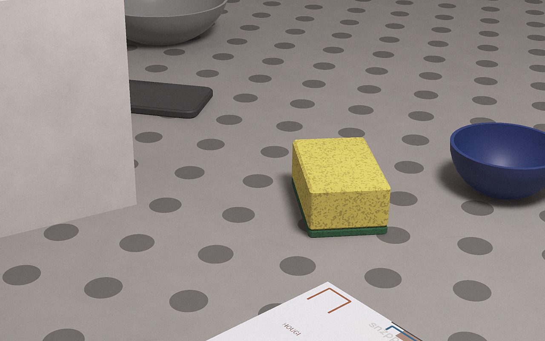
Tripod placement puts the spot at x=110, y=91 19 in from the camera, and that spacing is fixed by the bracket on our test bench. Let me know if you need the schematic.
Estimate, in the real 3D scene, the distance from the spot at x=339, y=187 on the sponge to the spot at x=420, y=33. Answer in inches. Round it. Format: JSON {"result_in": 16}
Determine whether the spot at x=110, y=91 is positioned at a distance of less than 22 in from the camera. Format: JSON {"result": true}
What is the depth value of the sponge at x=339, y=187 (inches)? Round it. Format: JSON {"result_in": 19}
